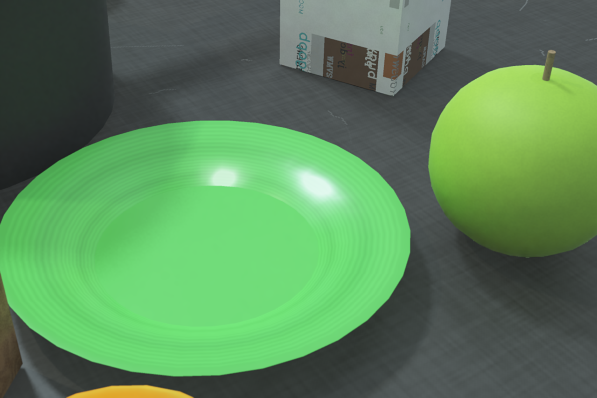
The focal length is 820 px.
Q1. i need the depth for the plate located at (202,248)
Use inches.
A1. 11.7in

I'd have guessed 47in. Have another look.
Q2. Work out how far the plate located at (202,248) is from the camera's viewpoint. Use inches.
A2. 11.7in

